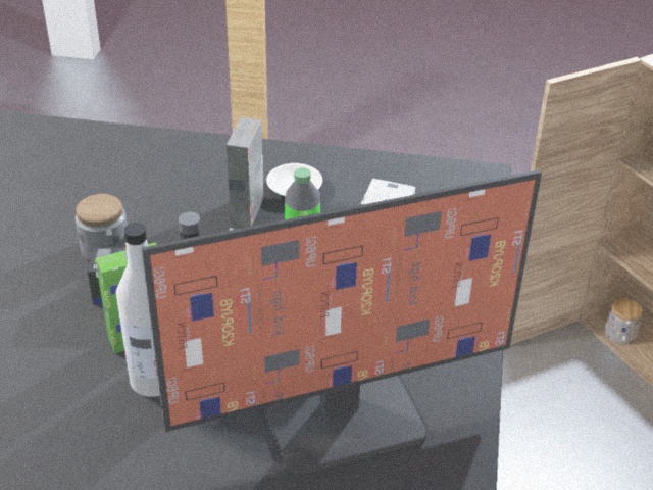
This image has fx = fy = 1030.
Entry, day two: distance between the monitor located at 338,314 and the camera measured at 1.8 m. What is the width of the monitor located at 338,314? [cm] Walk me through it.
Distance ≈ 180.0 cm, as given
Opposite edges: (157, 374), (516, 304)
Span in the image = sqrt((516 - 157)^2 + (374 - 304)^2) = 366 px
True span = distance * span in the image / focal length = 180.0 * 366 / 1030 = 64.0 cm
